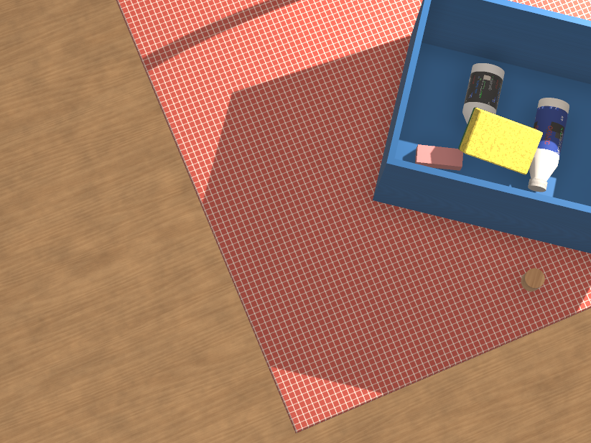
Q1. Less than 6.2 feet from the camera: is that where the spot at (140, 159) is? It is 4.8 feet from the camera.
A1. yes

